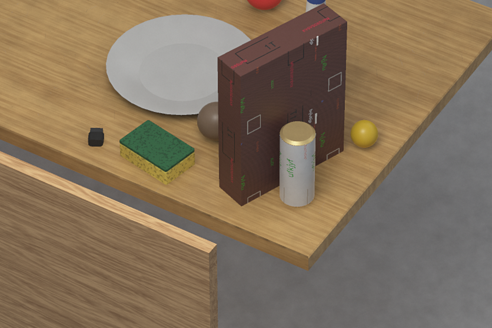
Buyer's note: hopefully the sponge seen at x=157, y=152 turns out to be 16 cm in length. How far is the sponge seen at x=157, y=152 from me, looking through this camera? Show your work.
Real size ≈ 10.8 cm
Opposite edges: (128, 133), (186, 170)
Size in pixels = √((186 - 128)² + (170 - 133)²) = 69 px
Focal length ≈ 2630 px
Depth = focal length × real size / size in pixels = 2630 × 10.8 / 69 = 411.7 cm
